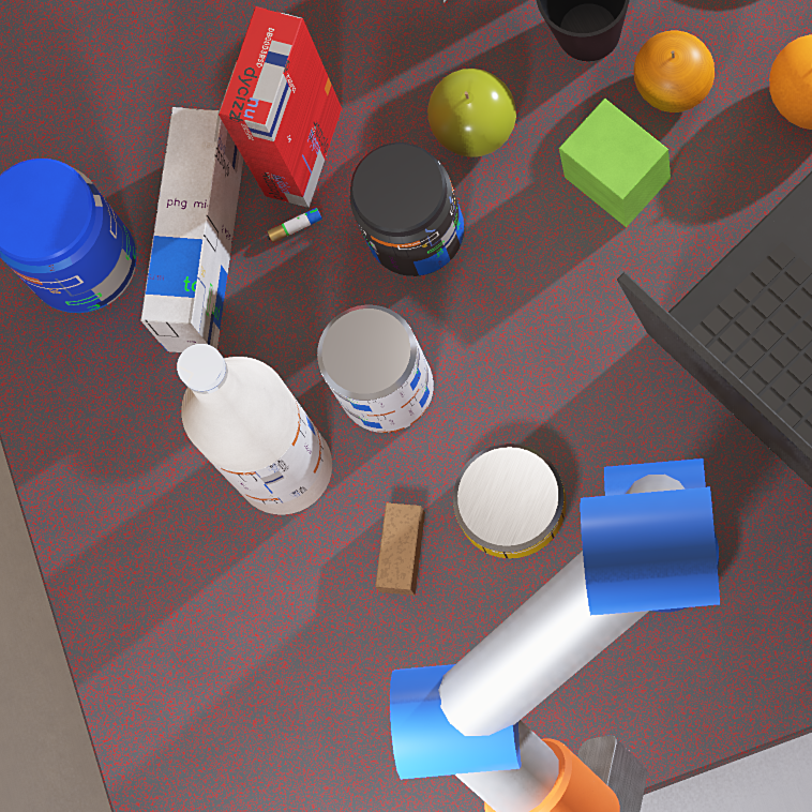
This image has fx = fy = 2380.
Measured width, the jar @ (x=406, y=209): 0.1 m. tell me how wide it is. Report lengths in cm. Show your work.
Real span = 10.0 cm, as given
There's nothing to calculate: the width is 10.0 cm.
